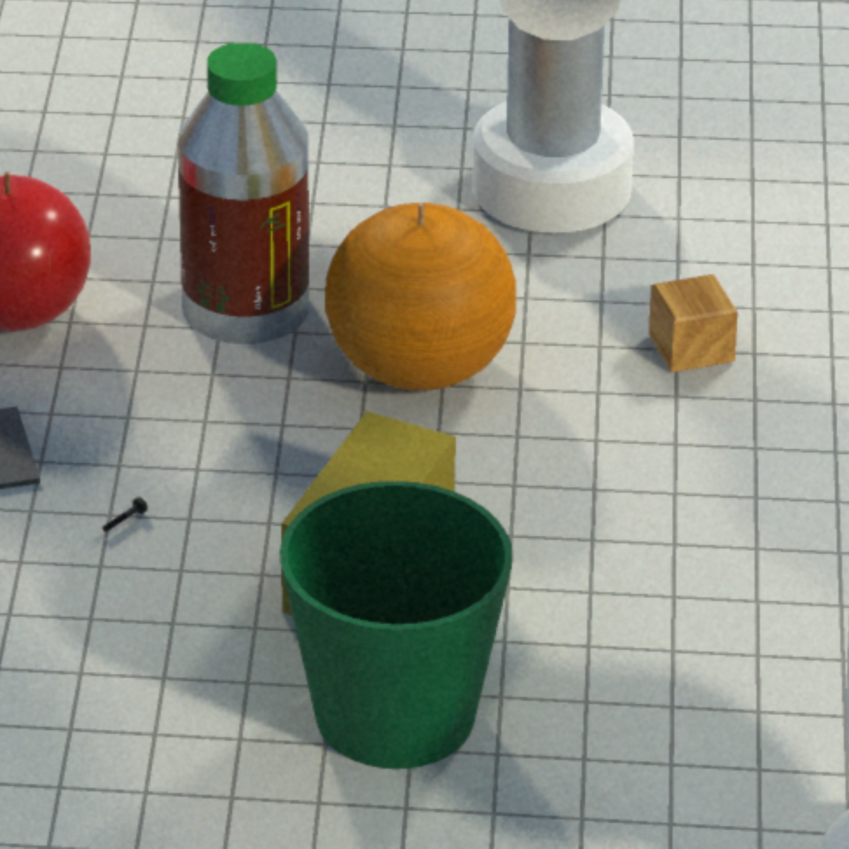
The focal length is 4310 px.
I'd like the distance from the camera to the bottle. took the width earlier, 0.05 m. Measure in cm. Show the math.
Real size: about 5.0 cm (your figure)
Opposite edges: (179, 193), (308, 193)
Apparent size = 308 - 179 = 129 px
Distance = focal length * real size / apparent size = 4310 * 5.0 / 129 = 167.1 cm
